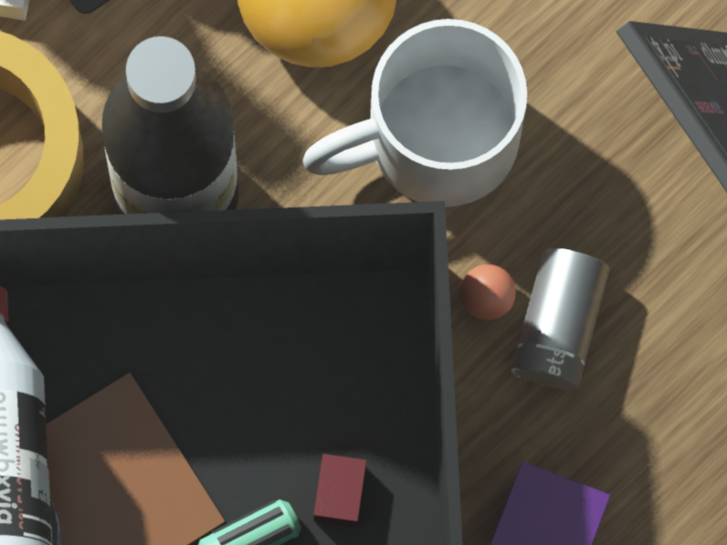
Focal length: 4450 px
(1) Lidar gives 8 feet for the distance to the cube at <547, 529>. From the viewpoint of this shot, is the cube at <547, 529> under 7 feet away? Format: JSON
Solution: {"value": false}
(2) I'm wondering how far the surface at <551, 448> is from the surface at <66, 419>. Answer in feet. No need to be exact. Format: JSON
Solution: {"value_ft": 1}
